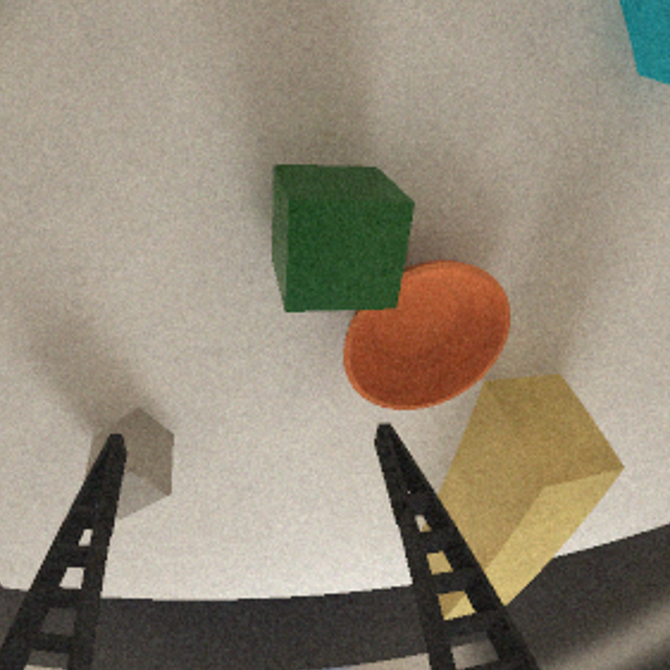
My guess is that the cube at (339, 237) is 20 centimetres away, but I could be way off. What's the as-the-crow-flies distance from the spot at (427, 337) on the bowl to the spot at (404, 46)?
around 13.5 centimetres
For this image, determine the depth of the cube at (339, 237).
around 15.2 centimetres
